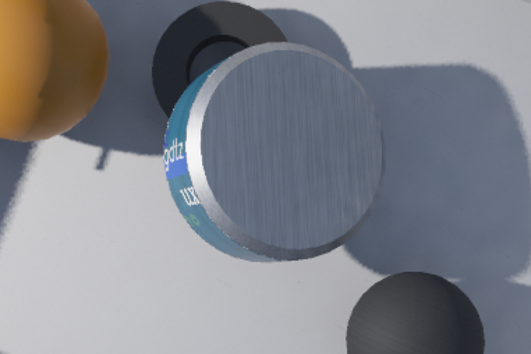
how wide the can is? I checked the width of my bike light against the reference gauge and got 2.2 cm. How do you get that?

Distance from the camera ~ 38.7 cm
Endpoints: (176, 205), (373, 107)
Apparent size = sqrt((373 - 176)**2 + (205 - 107)**2) = 220 px
Focal length ~ 990 px
Actual size = distance from the camera * apparent size / focal length = 38.7 * 220 / 990 = 8.6 cm
